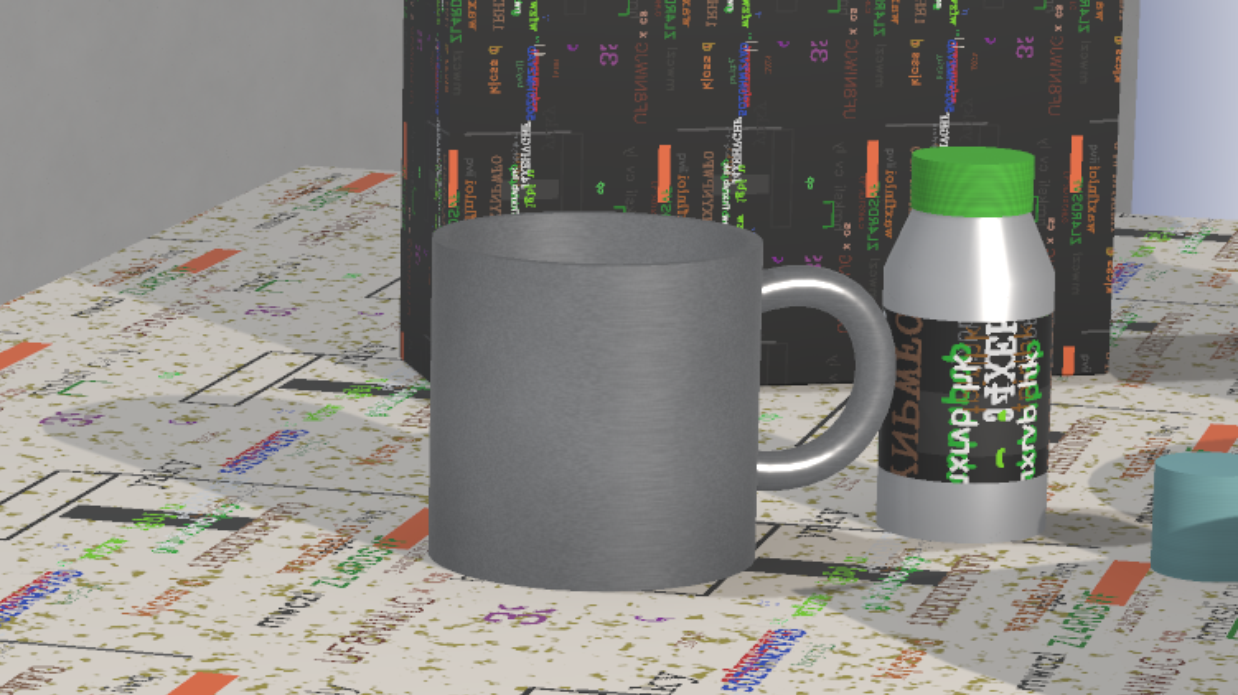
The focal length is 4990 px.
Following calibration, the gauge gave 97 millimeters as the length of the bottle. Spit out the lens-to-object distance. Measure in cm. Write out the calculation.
Real span = 9.7 cm (from the question)
Opposite edges: (960, 543), (973, 147)
Span in pixels = √((973 − 960)² + (543 − 147)²) = 396 px
Depth = focal length × real span / span in pixels = 4990 × 9.7 / 396 = 122.2 cm
